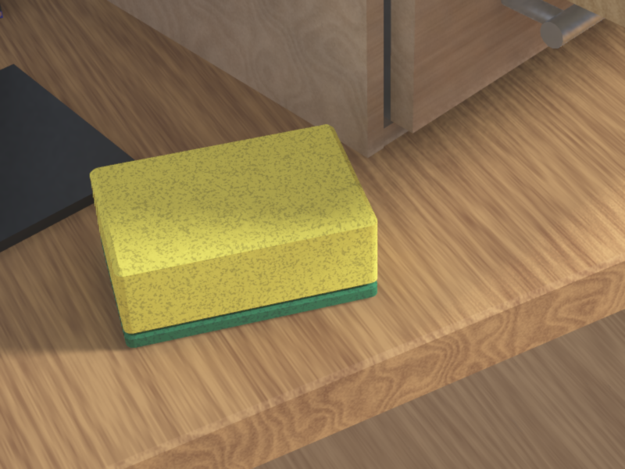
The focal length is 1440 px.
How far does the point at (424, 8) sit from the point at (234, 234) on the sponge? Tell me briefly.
Around 116 millimetres, point to point.

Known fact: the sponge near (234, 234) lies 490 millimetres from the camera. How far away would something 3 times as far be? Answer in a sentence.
That comes to 1470 millimetres.

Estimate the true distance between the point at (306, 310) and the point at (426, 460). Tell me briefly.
Straight line: 1045 millimetres.

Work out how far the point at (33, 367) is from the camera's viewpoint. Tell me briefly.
498 millimetres.

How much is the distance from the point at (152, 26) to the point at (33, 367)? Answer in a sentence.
I get 213 millimetres.

